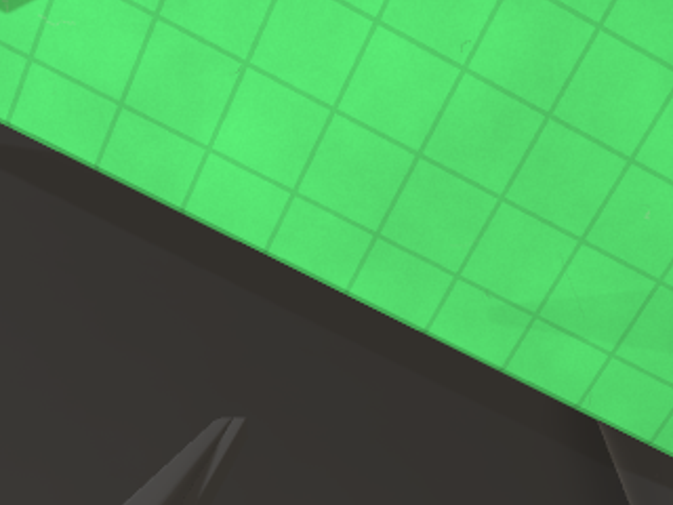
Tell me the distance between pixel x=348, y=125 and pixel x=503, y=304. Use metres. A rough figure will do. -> 0.06 m or so.
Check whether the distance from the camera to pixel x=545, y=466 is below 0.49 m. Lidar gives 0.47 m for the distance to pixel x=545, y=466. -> yep
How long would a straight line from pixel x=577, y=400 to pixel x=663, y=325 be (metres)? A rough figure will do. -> 0.03 m
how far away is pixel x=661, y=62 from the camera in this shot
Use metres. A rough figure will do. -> The depth is 0.14 m.
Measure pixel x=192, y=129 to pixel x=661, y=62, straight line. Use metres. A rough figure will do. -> Straight line: 0.11 m.
